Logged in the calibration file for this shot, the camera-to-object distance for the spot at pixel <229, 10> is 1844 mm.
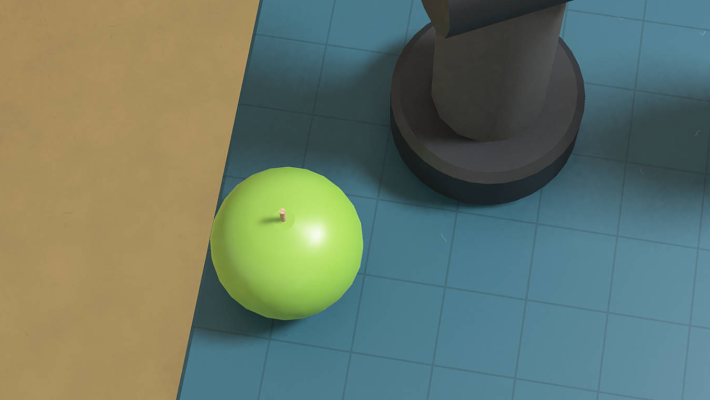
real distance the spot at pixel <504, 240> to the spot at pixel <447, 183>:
44 mm
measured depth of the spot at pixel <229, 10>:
1844 mm
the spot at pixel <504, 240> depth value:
887 mm
